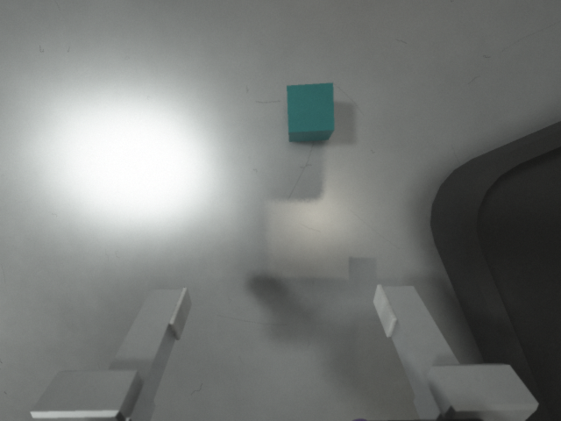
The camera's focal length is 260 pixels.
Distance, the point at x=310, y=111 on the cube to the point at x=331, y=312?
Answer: 11.8 cm
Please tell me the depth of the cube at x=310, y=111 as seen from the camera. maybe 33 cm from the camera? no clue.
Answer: 13 cm
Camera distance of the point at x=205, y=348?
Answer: 16.4 cm
